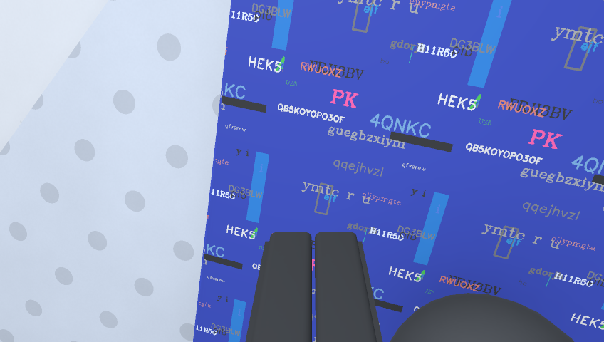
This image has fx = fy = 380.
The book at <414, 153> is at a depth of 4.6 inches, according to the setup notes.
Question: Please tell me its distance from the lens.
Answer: 4.6 inches.

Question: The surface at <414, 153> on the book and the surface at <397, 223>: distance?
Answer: 0.9 inches.

